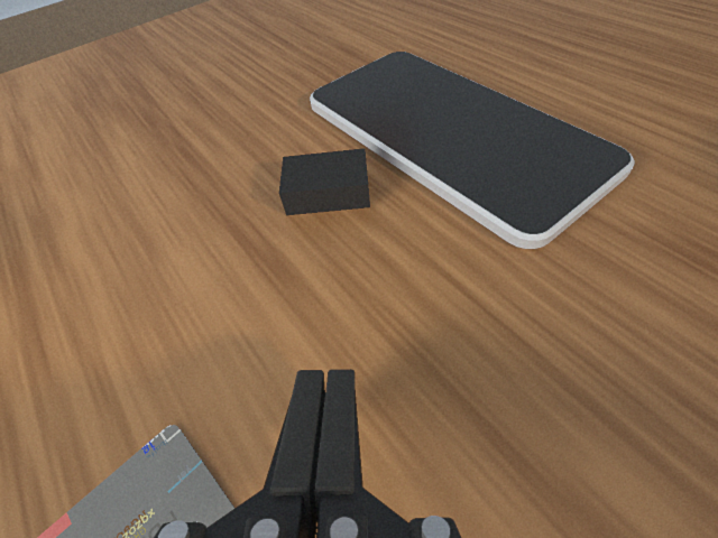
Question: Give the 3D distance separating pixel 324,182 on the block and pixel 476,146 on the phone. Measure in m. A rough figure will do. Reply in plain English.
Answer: Around 0.07 m, point to point.

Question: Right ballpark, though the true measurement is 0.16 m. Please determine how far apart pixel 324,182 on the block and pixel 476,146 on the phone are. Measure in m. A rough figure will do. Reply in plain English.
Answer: Based on your figure, 0.16 m.

